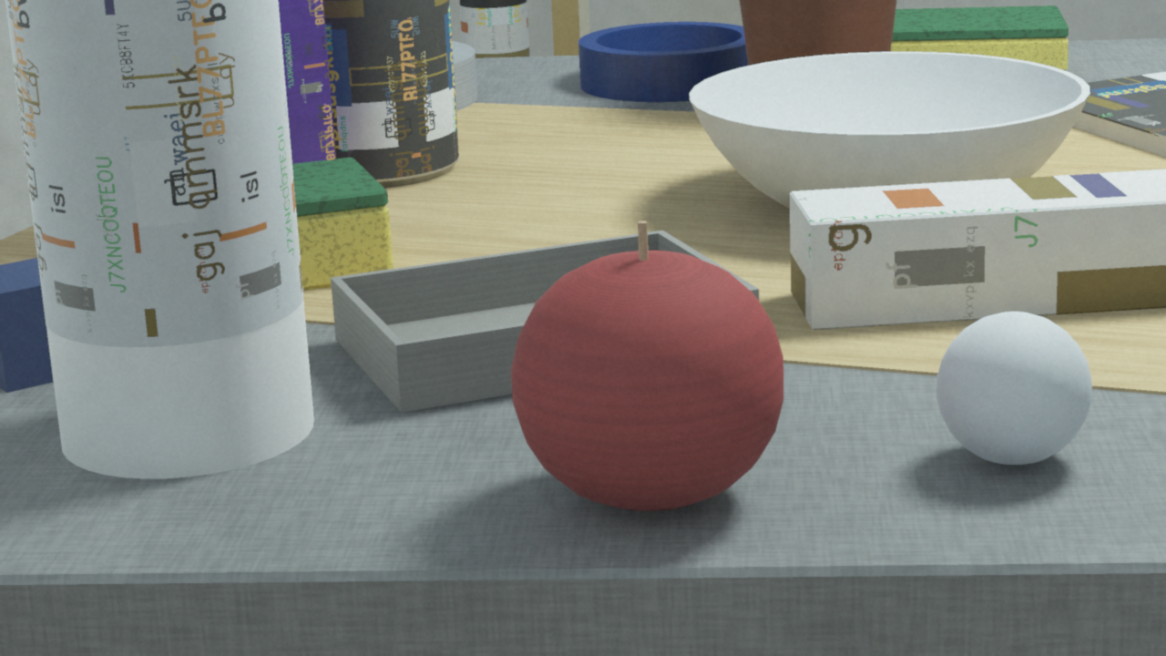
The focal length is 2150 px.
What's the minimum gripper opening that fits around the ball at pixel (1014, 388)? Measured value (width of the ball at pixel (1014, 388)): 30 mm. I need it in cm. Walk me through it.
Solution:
True size = 3.0 cm (your figure)
No estimate is needed, so the answer is 3.0 cm.
